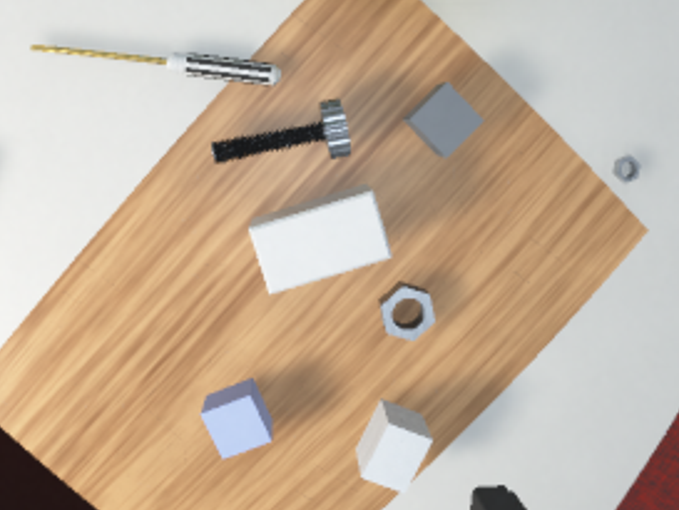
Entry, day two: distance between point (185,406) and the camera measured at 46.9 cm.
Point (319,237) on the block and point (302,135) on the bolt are 6 cm apart.
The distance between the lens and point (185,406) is 46.9 cm.
